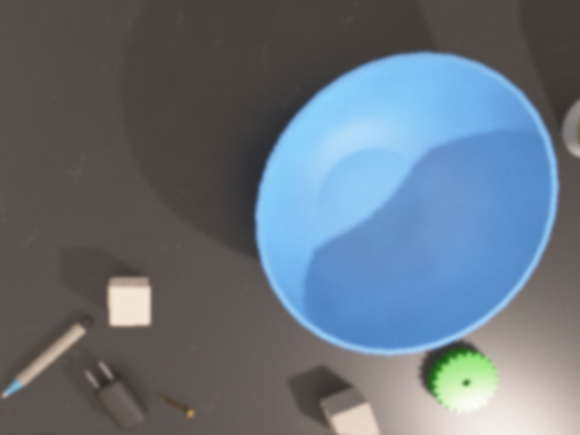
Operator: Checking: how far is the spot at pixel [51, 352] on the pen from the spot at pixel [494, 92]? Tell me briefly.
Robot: Just about 13.3 in.
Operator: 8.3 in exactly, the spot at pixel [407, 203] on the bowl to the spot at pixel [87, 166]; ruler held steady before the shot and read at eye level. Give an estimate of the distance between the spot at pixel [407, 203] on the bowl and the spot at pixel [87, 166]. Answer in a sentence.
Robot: The stated value is 8.3 in.
